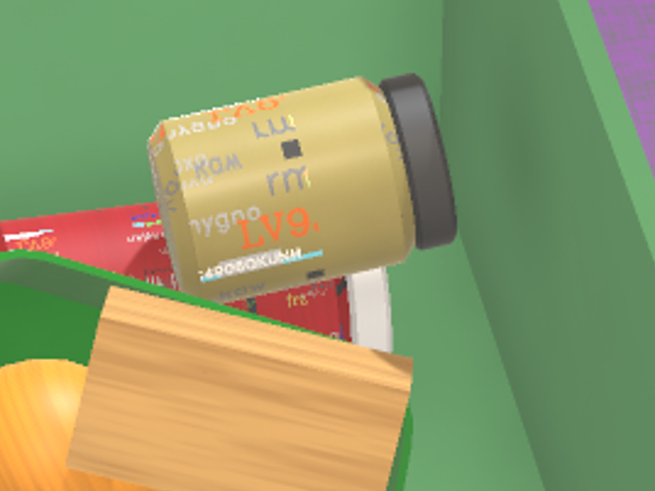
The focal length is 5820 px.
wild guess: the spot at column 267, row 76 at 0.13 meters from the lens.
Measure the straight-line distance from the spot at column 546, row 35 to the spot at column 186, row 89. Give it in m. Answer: about 0.23 meters
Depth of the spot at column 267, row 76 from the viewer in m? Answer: about 2.19 meters
